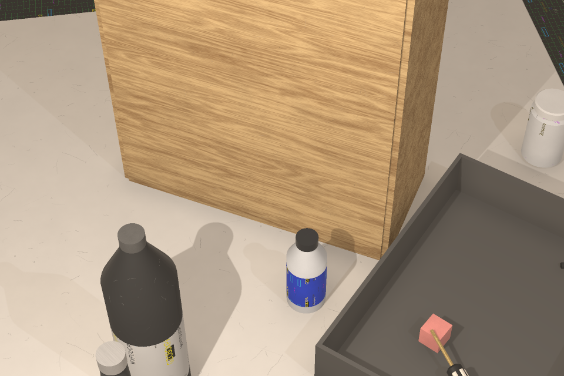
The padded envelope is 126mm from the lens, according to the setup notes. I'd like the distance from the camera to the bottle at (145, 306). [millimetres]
1184mm
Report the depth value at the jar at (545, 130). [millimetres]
1571mm
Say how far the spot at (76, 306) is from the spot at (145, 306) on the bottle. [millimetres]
317mm
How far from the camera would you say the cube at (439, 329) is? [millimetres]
1399mm
